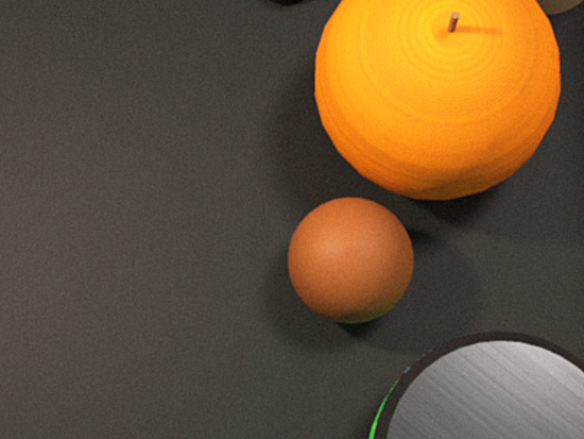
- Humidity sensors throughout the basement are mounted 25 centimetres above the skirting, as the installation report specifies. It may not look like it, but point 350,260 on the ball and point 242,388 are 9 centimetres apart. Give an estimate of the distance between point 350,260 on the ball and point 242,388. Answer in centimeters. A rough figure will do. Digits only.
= 9
